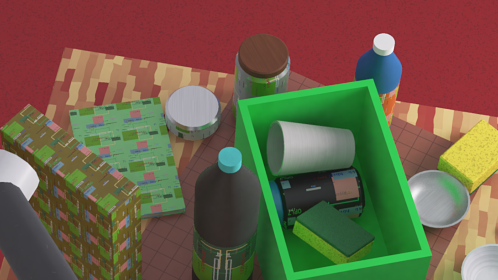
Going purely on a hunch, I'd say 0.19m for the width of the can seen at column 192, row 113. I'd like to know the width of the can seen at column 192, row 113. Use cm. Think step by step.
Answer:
Depth ≈ 244.0 cm
Endpoints: (165, 112), (220, 112)
Apparent span = 220 − 165 = 55 px
Focal length ≈ 1610 px
Actual span = depth × apparent span ÷ focal length = 244.0 × 55 ÷ 1610 = 8.3 cm
